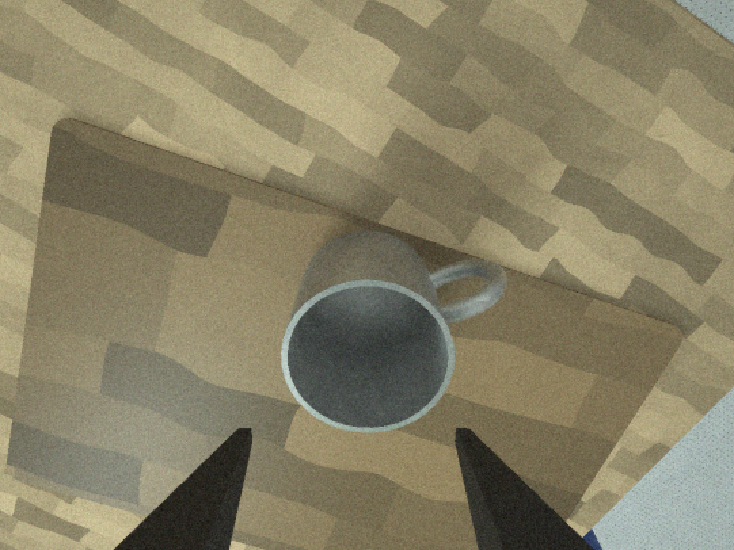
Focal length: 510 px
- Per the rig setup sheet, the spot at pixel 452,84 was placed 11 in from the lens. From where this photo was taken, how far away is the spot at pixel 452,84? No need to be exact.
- 11 in
